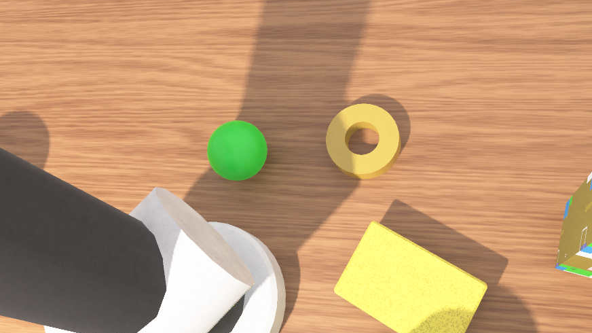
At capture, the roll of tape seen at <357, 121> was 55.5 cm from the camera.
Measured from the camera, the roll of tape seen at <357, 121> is 55.5 cm away.
